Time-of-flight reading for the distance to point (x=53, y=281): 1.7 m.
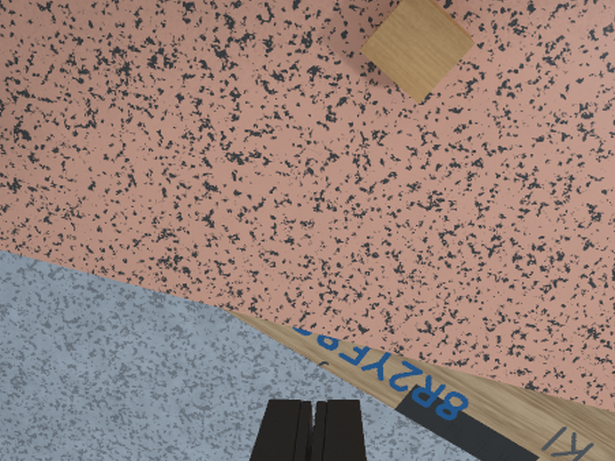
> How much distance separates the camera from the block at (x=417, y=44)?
The depth is 0.355 m.
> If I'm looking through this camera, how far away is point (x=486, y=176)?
The camera is 0.427 m from point (x=486, y=176).
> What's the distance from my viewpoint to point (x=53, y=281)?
1.7 m from the camera.
